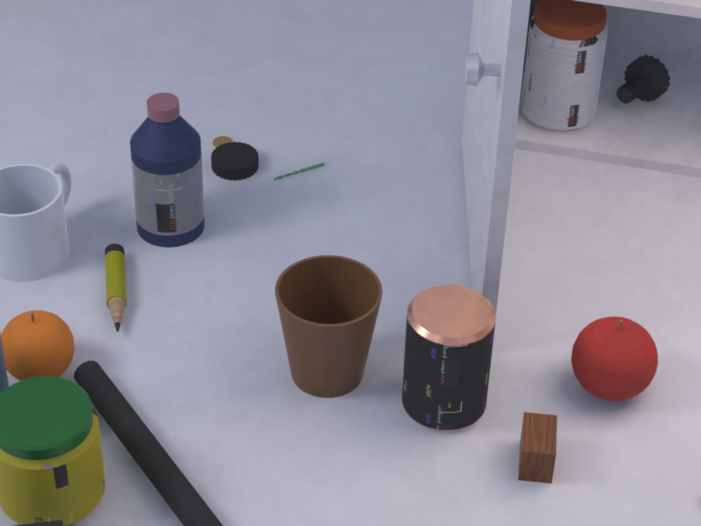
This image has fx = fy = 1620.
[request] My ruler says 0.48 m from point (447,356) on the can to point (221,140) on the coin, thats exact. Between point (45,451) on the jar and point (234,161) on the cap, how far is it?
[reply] 0.5 m
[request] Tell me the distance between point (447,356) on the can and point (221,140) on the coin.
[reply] 0.48 m
